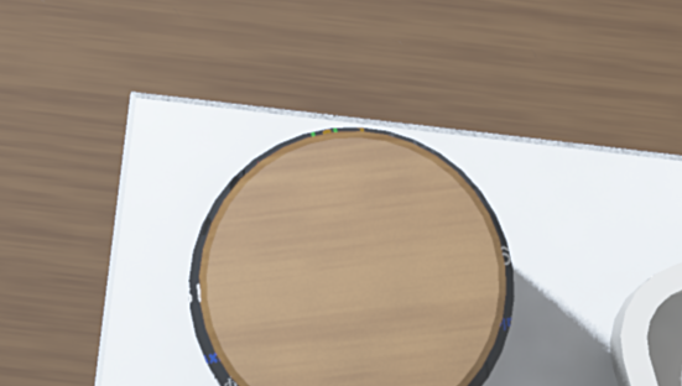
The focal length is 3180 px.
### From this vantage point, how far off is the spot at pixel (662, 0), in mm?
I'd estimate 1785 millimetres.

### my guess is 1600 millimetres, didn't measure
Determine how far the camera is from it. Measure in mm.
Estimated at 1785 millimetres.

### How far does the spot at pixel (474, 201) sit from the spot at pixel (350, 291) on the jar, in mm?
I get 41 millimetres.

